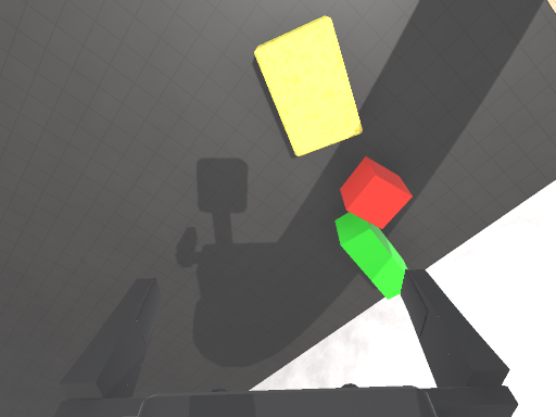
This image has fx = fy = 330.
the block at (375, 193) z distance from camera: 0.315 meters
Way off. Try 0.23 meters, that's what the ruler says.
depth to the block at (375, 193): 0.23 meters
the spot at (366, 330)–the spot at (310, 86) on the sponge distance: 0.477 meters
